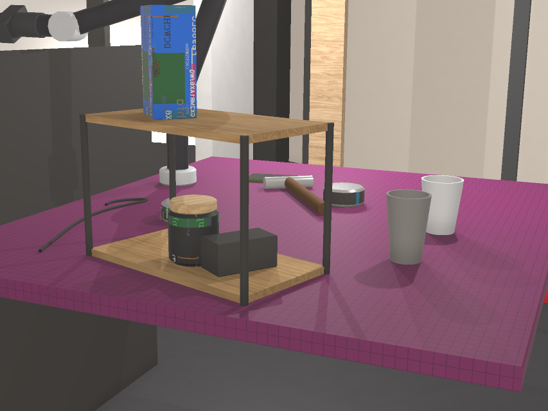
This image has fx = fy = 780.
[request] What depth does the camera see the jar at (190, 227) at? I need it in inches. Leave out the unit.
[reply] 44.4
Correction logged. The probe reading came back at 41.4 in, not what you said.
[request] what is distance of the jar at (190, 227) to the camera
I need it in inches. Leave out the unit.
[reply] 41.4
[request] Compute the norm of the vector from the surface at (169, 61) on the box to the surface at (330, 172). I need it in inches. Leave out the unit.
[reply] 10.3
